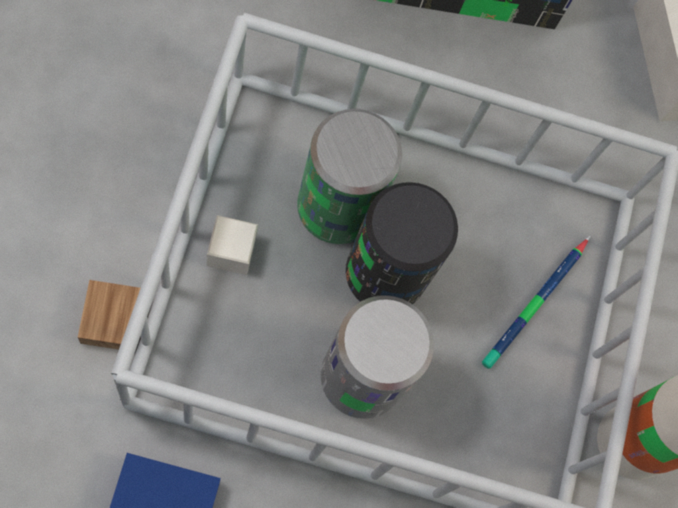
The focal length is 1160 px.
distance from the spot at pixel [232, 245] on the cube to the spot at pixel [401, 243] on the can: 148 millimetres
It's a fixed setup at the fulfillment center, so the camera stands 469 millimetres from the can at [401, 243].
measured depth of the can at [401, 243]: 469 millimetres
